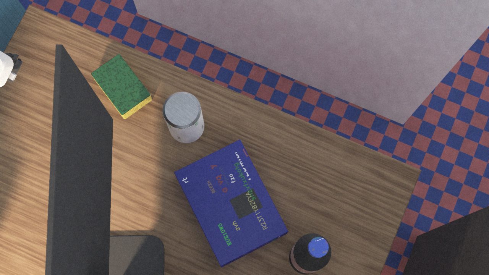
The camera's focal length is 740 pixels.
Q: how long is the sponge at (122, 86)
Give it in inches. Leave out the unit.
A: 4.2
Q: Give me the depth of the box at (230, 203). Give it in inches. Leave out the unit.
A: 51.6
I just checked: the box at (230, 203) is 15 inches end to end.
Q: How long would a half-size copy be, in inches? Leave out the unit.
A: 7.5
